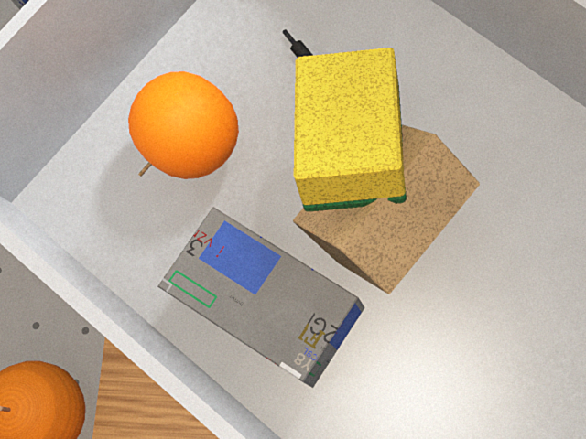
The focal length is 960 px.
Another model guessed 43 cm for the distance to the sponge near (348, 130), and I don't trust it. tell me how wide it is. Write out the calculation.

Distance from the camera ≈ 52.5 cm
Endpoints: (294, 133), (401, 126)
Size in the image = √((401 - 294)² + (133 - 126)²) = 107 px
True size = distance from the camera × size in the image / focal length = 52.5 × 107 / 960 = 5.9 cm
